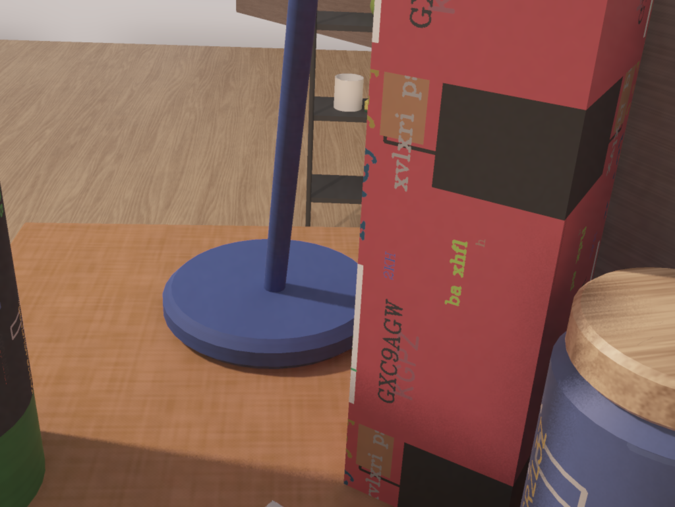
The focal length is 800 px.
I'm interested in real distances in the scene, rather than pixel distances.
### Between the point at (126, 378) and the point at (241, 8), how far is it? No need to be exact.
A string stretched from the point at (241, 8) to the point at (126, 378) would measure 537cm.

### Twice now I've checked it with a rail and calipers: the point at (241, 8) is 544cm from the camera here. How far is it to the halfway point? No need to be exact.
It works out to 272cm.

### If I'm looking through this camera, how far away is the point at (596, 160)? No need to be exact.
Relative to the camera, the point at (596, 160) sits at a depth of 26cm.

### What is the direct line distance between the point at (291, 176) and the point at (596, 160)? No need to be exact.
Measured in 3D, the distance from the point at (291, 176) to the point at (596, 160) is 16cm.

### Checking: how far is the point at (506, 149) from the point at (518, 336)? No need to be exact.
Between the point at (506, 149) and the point at (518, 336), the distance is 6cm.

